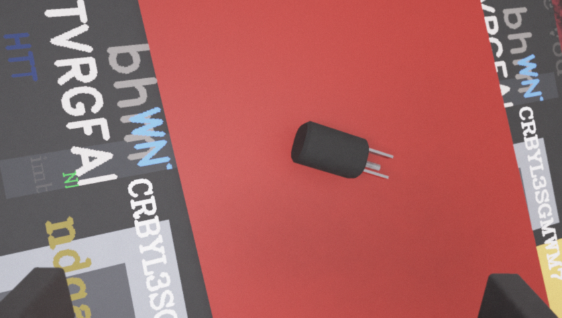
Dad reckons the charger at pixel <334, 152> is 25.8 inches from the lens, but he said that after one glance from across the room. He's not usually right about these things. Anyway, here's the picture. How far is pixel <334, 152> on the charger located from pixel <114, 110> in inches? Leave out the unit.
4.9
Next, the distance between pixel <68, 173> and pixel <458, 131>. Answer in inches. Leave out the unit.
9.7
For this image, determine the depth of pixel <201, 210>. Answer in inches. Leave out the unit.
8.2
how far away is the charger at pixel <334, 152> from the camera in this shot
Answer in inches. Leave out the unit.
8
